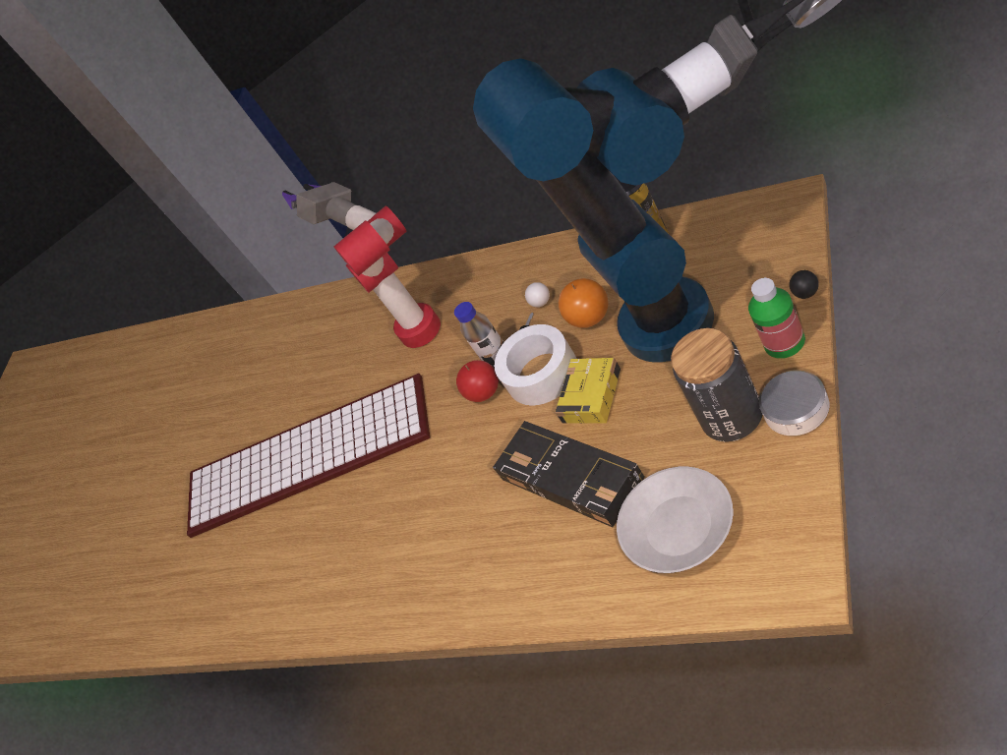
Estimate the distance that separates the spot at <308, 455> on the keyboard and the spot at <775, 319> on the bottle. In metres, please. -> approximately 0.76 m
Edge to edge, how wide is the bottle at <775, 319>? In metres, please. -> approximately 0.06 m
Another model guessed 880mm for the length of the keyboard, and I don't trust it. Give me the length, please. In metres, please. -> approximately 0.43 m
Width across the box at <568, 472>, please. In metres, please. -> approximately 0.09 m
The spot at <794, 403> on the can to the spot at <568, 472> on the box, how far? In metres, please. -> approximately 0.31 m
